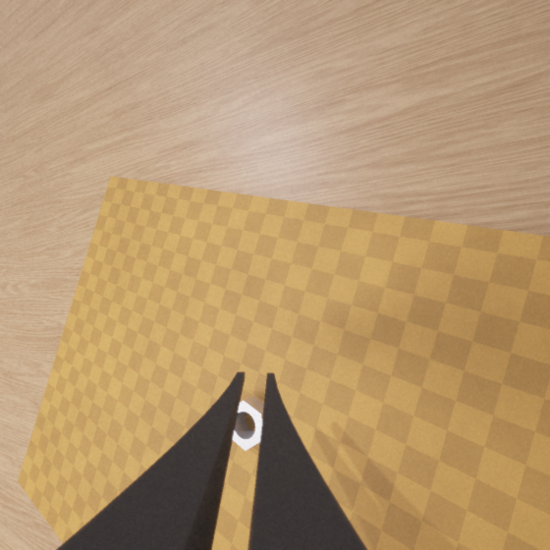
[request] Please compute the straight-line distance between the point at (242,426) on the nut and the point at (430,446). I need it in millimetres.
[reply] 113mm
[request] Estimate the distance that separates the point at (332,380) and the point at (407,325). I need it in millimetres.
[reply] 55mm
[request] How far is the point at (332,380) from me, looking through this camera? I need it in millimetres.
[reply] 170mm
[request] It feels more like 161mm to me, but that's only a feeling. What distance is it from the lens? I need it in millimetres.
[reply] 170mm
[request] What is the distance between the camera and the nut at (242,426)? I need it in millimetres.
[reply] 186mm
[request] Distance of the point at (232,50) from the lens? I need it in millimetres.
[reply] 251mm
